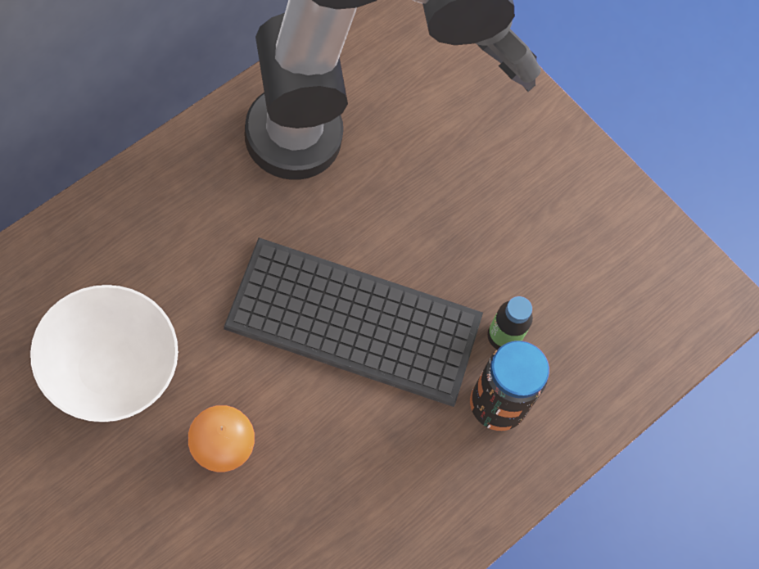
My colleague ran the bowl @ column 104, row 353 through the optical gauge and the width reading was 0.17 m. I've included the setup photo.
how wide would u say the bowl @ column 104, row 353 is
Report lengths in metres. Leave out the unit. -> 0.17
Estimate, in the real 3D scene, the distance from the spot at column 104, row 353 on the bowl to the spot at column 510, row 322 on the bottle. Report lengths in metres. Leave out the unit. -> 0.49
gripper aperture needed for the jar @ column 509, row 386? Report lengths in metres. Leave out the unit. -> 0.07
